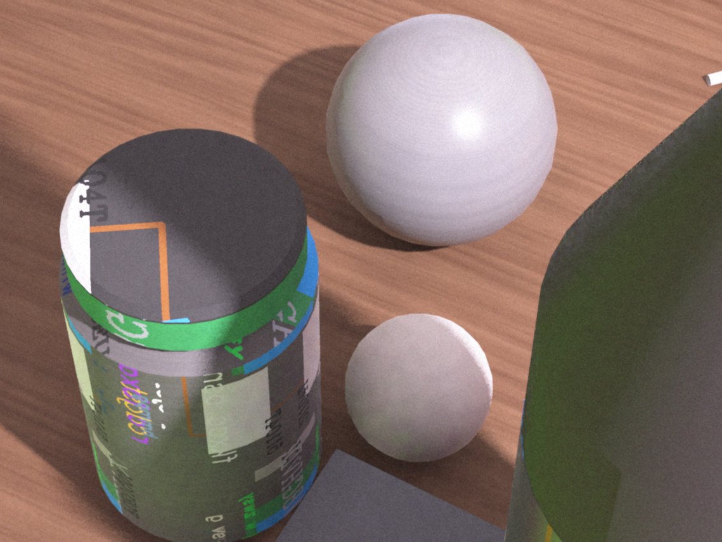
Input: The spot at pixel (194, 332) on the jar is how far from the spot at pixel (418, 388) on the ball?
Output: 8.6 cm.
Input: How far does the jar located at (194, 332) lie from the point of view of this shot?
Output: 41.8 cm.
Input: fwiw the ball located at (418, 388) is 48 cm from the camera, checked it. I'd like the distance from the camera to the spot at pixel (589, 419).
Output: 29.7 cm.
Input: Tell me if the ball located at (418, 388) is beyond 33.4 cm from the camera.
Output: Yep.
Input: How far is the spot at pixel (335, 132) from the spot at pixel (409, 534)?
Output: 13.3 cm.
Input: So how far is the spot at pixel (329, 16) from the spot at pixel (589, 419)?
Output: 33.2 cm.
